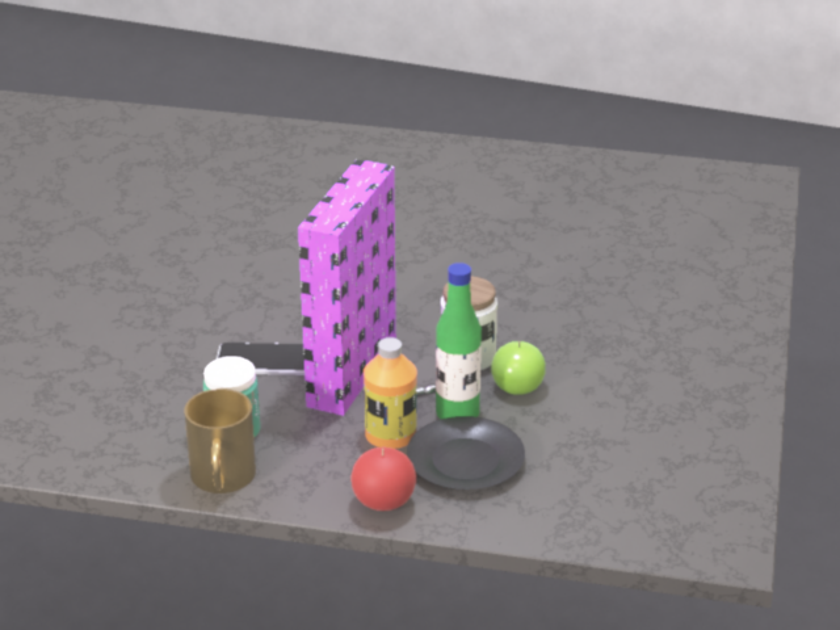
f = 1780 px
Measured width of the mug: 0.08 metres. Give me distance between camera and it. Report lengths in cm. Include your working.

Real size = 8.0 cm (your figure)
Endpoints: (188, 443), (252, 438)
Size in the image = √((252 - 188)² + (443 - 438)²) = 64 px
Distance = focal length · real size / size in the image = 1780 · 8.0 / 64 = 222.5 cm
